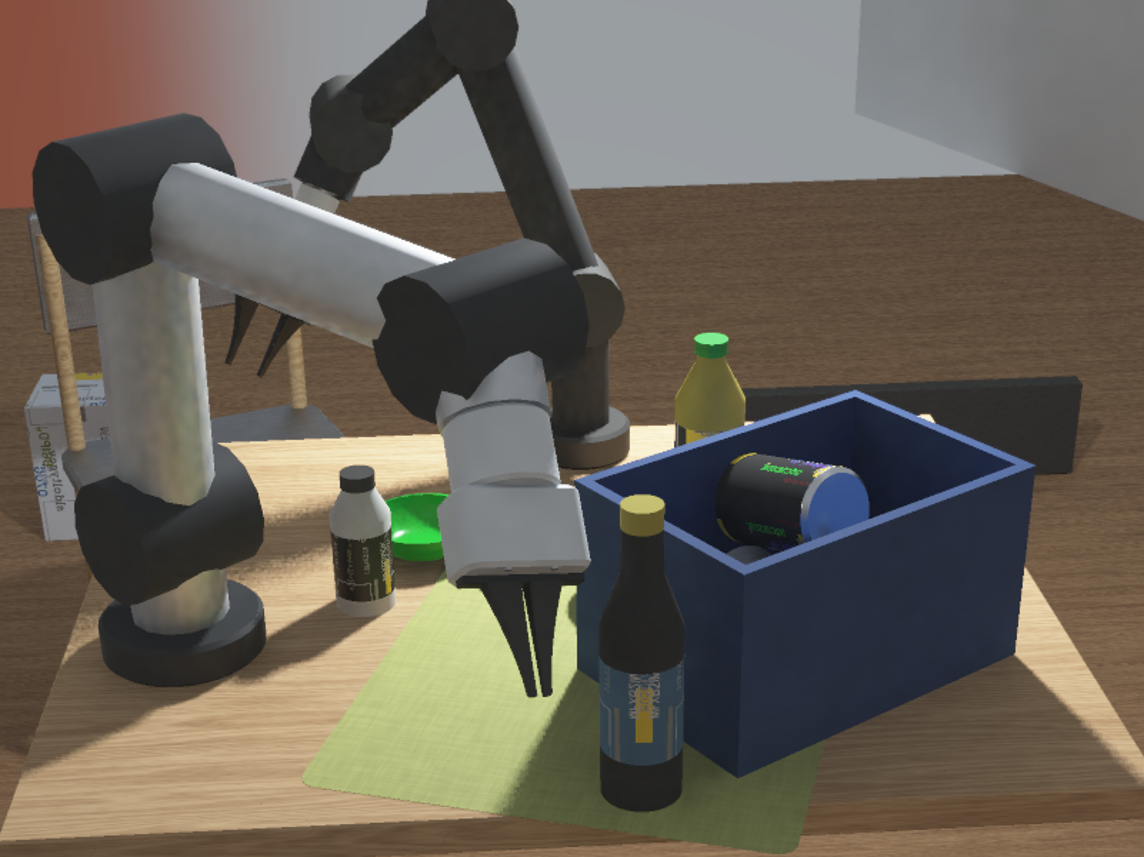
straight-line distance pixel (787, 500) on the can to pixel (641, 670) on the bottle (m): 0.23
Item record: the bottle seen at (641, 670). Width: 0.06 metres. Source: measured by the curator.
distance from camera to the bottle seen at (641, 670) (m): 1.29
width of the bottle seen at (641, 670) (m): 0.06
